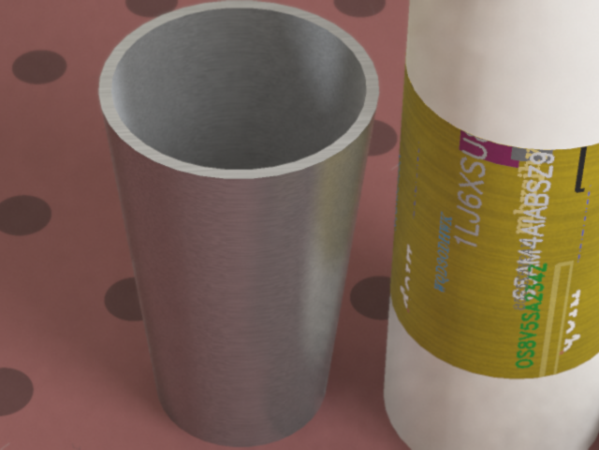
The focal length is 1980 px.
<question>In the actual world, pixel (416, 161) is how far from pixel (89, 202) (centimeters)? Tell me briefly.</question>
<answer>Between pixel (416, 161) and pixel (89, 202), the distance is 15.8 cm.</answer>
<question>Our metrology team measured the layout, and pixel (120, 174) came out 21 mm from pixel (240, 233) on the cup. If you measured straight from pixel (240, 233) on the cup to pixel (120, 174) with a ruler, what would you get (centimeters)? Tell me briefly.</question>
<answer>As the crow flies, pixel (240, 233) on the cup to pixel (120, 174) is 2.1 cm.</answer>
